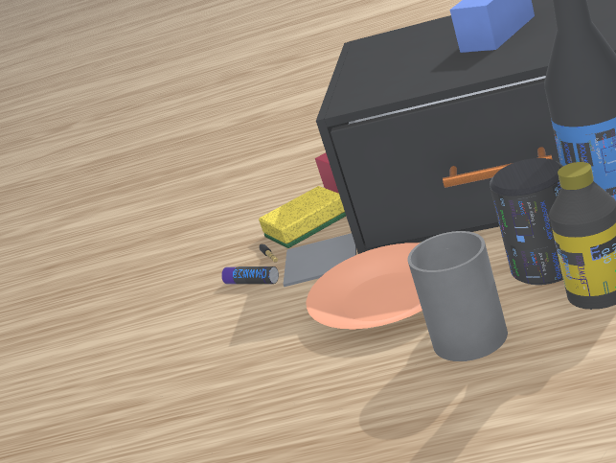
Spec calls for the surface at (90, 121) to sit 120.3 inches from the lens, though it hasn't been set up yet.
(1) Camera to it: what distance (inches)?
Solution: 82.1 inches
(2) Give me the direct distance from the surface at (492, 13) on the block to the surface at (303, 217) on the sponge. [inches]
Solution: 13.3 inches
